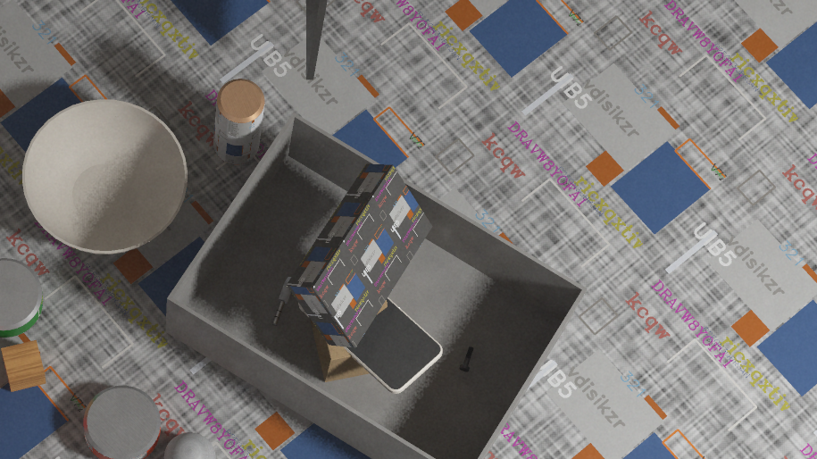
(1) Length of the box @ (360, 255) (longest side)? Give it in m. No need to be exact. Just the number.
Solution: 0.2
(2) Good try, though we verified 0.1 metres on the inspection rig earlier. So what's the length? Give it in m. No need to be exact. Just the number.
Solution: 0.1
